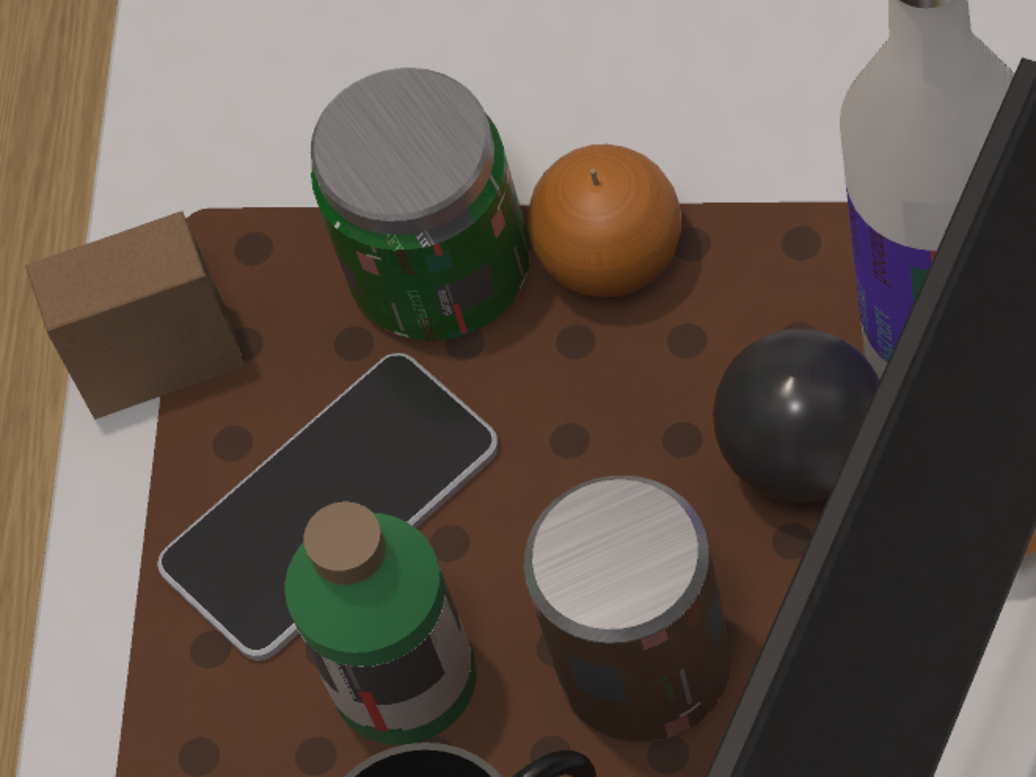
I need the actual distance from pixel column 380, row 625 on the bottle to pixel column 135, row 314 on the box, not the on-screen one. about 0.21 metres
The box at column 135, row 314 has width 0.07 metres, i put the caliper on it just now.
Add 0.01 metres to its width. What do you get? 0.08 metres
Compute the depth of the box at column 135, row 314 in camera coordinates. about 1.43 metres
